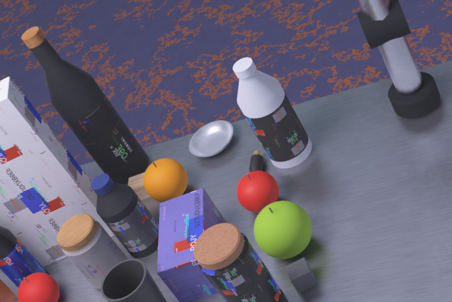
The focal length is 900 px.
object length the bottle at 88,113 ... 0.298m
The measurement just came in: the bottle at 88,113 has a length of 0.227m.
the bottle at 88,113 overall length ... 0.227m
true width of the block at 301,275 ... 0.023m
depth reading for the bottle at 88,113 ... 1.062m
